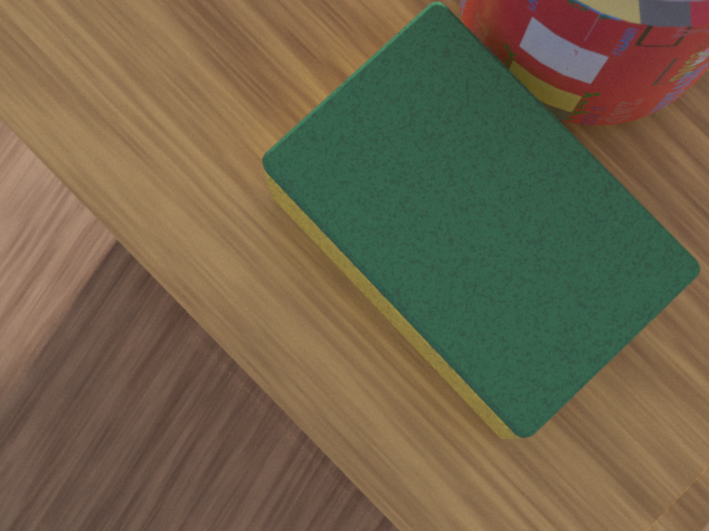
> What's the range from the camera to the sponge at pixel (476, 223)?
~11.9 in
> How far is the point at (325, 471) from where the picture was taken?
~34.8 in
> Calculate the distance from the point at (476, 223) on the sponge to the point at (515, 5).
~2 in
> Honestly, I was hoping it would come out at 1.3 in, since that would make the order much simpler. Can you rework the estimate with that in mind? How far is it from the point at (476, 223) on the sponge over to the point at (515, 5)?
~2 in
